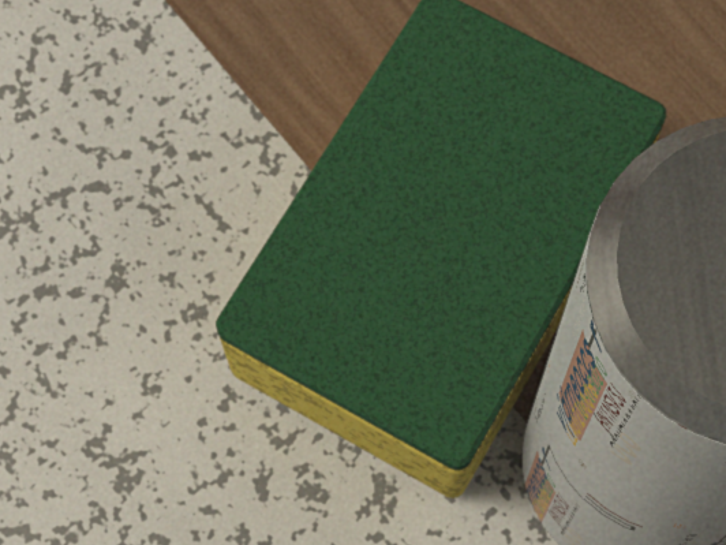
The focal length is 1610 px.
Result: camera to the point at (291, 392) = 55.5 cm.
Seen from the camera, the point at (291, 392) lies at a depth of 55.5 cm.
